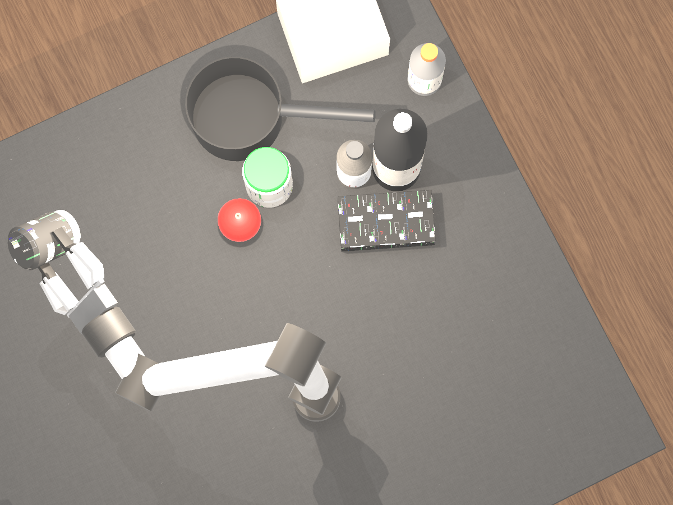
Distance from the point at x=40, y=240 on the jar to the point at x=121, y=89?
1.8 feet

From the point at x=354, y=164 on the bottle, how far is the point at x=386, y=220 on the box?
0.5 feet

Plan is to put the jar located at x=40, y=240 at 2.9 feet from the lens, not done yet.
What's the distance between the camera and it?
8 feet

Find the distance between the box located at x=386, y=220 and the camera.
9.2 feet

